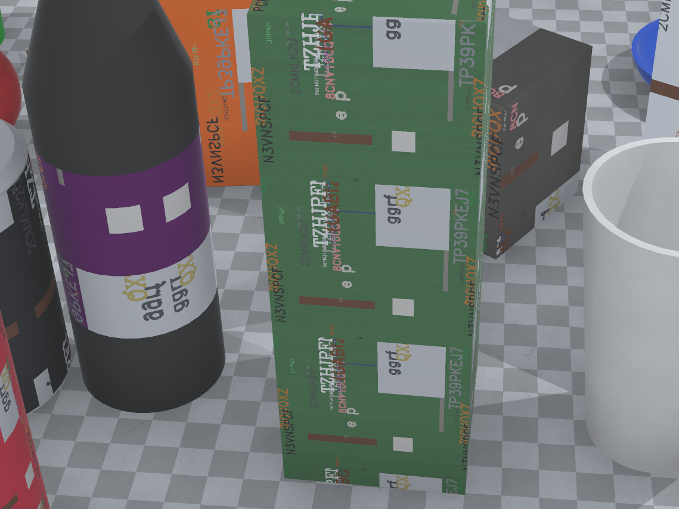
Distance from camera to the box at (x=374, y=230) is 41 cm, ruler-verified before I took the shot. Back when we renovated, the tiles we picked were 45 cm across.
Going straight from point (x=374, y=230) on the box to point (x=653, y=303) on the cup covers 10 cm.
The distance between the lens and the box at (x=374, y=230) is 41 cm.
